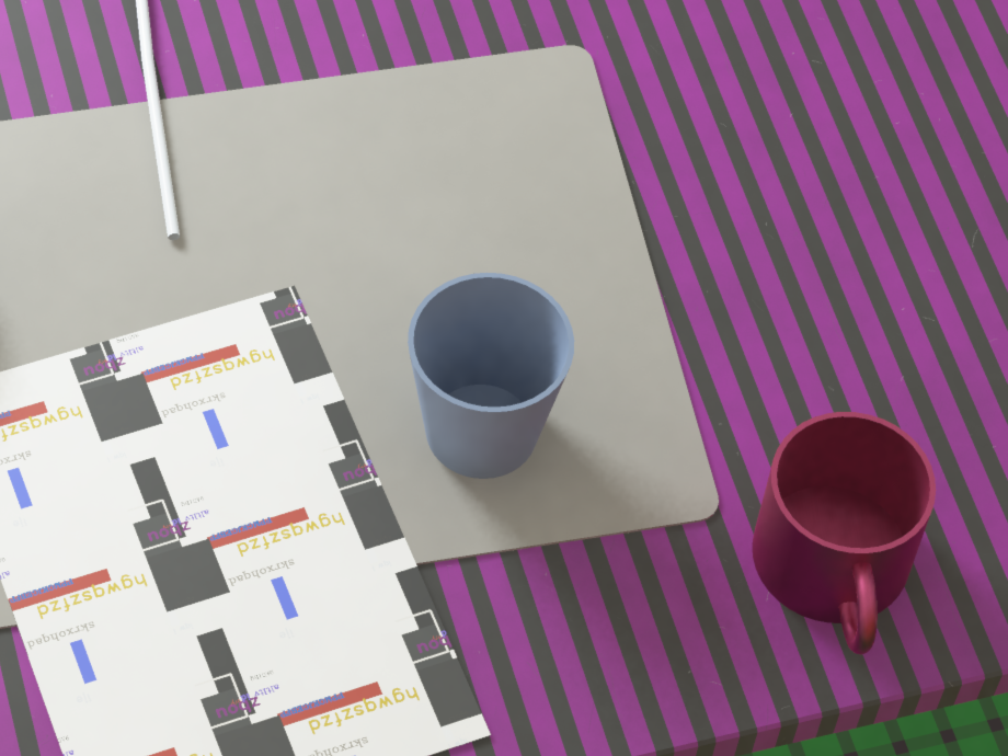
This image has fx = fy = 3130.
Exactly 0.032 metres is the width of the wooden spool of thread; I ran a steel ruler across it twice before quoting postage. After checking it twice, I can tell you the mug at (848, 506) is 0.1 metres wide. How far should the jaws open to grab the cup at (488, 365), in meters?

0.1 metres

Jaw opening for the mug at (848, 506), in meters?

0.1 metres

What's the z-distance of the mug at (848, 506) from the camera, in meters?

2.03 metres

